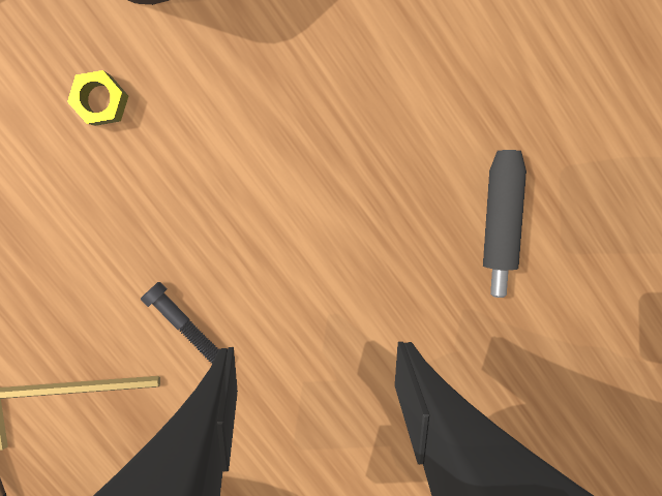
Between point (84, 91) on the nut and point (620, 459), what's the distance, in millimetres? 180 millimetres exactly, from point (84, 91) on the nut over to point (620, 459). 180 millimetres
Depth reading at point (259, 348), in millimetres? 143 millimetres
